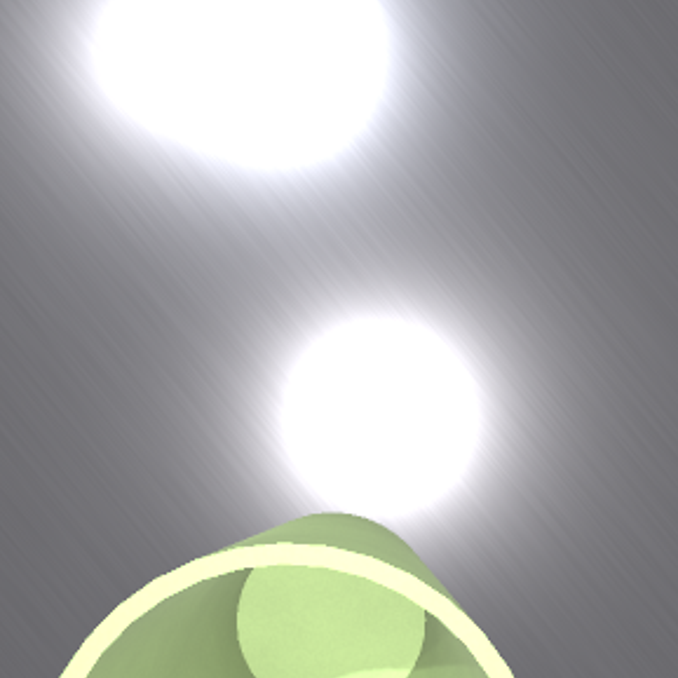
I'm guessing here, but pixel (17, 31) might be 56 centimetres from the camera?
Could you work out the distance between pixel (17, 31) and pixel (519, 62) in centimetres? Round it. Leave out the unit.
12

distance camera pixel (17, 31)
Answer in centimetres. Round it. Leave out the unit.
26

